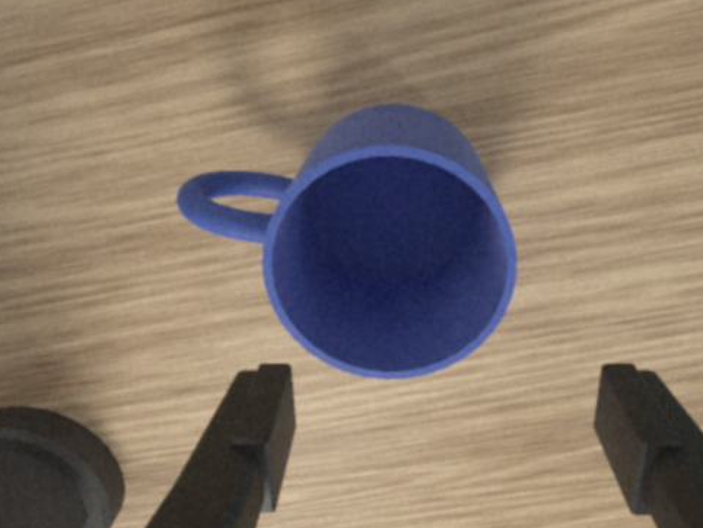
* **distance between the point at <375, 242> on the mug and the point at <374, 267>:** 12 millimeters
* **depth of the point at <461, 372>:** 292 millimeters
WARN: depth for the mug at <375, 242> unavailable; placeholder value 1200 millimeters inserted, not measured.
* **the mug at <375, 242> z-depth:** 265 millimeters
